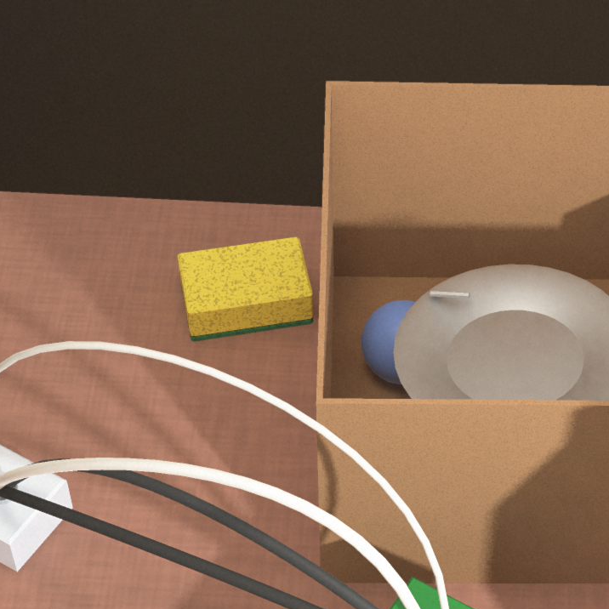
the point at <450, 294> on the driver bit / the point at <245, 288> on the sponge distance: 0.2 m
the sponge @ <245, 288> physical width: 0.1 m
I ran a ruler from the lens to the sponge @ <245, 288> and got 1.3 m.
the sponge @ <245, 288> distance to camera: 1.3 m
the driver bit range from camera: 1.2 m
